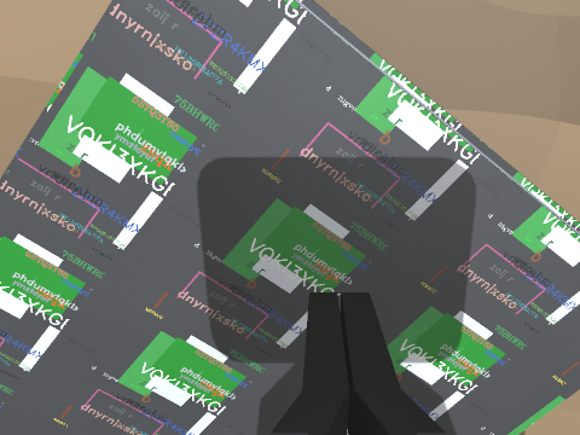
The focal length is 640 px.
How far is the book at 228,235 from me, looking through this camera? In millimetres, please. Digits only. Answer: 153
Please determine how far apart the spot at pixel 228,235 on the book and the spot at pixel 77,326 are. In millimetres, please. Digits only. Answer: 50
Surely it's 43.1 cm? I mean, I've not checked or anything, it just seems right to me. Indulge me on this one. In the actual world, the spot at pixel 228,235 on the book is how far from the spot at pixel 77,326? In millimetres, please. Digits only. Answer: 50
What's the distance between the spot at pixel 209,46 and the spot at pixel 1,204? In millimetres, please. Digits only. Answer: 63
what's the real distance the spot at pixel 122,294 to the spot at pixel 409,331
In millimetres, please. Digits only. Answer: 75
